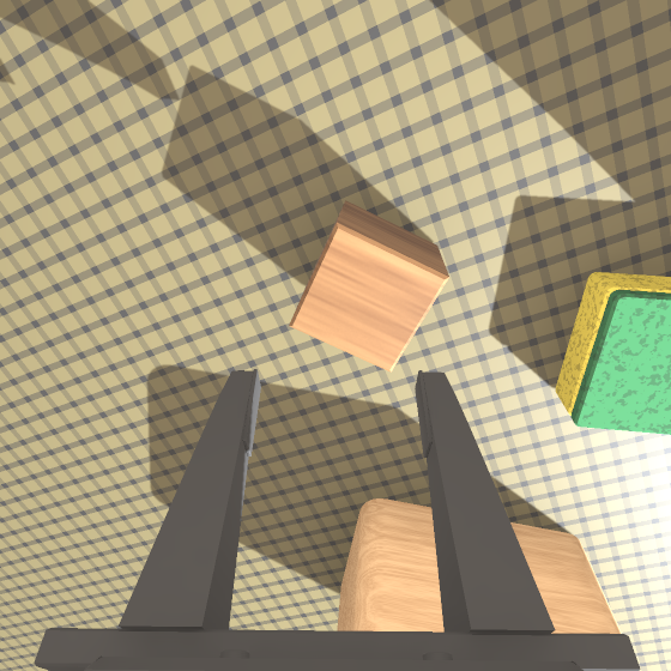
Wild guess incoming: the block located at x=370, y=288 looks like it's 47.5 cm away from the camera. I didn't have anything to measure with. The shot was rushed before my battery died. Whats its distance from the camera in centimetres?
Depth: 16 cm.
